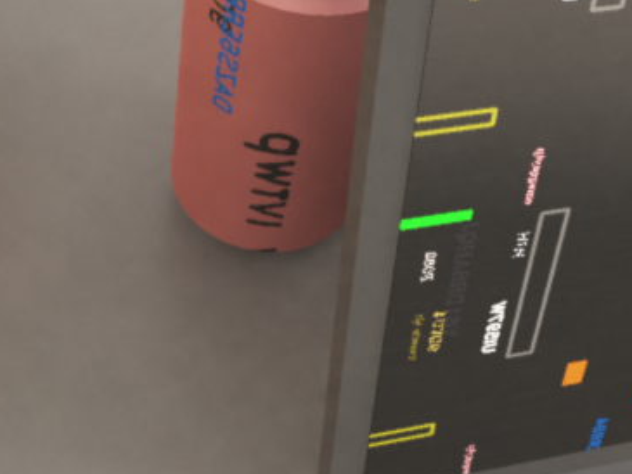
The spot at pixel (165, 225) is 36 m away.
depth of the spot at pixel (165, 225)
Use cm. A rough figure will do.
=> Roughly 36 centimeters. The 36 m figure must have the wrong number or unit.
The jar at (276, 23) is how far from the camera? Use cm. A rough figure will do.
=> 27 centimeters
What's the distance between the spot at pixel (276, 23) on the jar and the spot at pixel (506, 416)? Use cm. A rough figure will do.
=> 11 centimeters
